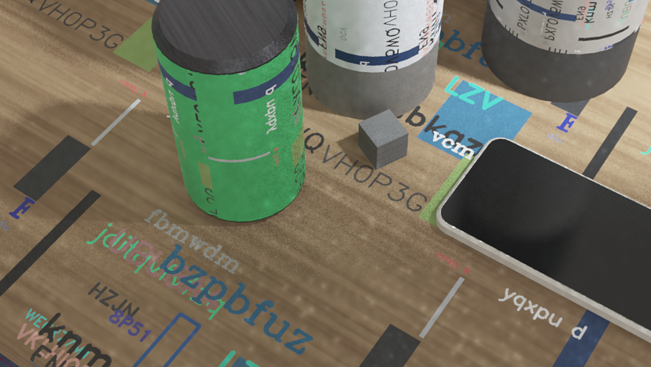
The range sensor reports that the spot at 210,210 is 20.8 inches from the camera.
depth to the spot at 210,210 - 20.8 inches
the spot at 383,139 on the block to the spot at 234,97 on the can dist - 4.6 inches
